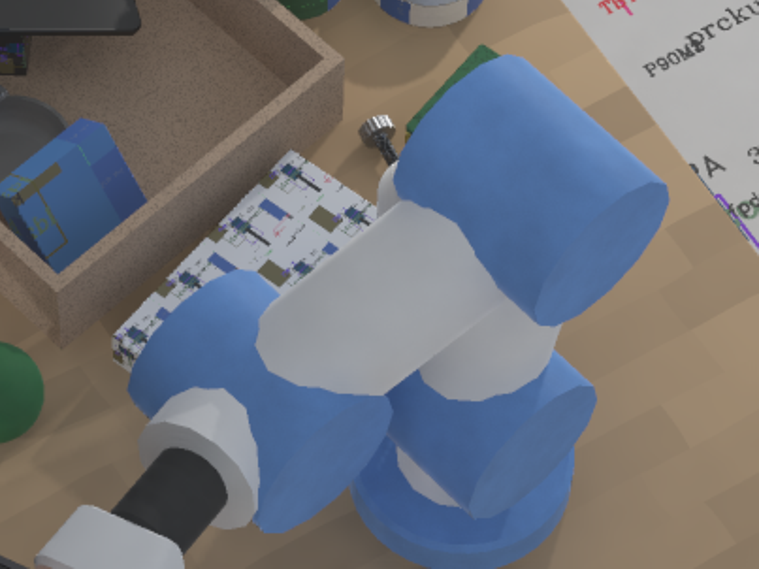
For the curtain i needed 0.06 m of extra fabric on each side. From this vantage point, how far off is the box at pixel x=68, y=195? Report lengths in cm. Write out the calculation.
Physical size ≈ 8.8 cm
Opposite edges: (17, 237), (120, 154)
Size in the image = √((120 - 17)² + (237 - 154)²) = 132 px
Focal length ≈ 4080 px
Depth = focal length · physical size / size in the image = 4080 · 8.8 / 132 = 272.0 cm
